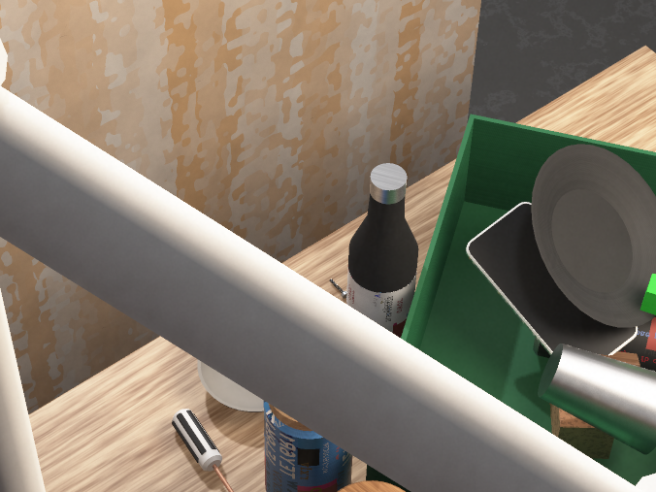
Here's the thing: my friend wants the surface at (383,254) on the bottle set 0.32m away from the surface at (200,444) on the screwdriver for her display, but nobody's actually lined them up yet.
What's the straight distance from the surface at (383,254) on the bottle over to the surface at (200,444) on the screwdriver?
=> roughly 0.23m
